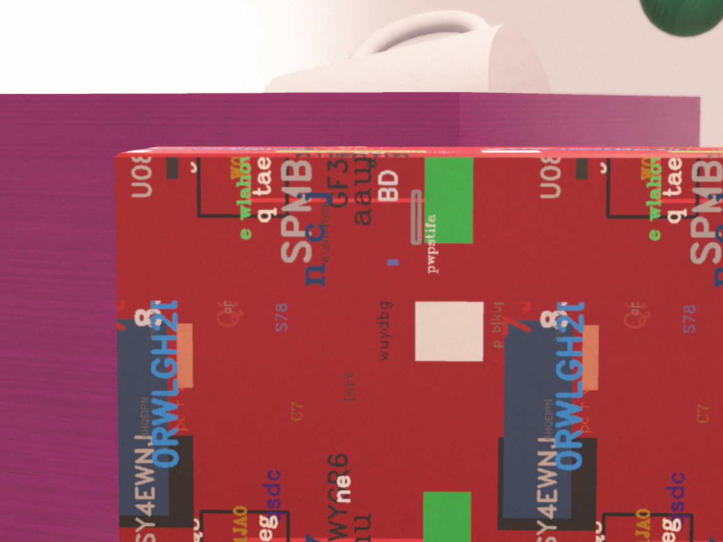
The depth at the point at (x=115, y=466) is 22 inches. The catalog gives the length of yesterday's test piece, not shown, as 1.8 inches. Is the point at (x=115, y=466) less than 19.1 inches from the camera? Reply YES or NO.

NO

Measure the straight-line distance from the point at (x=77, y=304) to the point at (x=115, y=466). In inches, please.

2.1 inches

